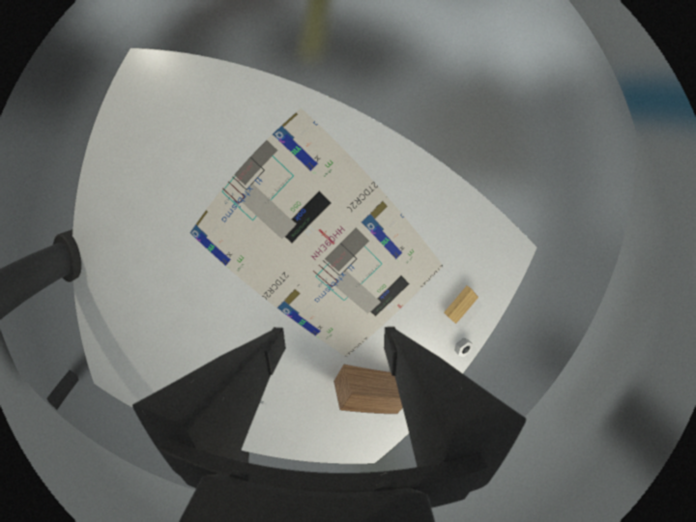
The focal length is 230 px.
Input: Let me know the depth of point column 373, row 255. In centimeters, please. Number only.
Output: 31.1
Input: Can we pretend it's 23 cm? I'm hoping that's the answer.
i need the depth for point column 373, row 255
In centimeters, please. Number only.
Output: 31.1
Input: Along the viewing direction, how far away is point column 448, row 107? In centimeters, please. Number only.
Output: 95.6
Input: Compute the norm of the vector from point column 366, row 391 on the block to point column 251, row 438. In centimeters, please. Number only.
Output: 33.3
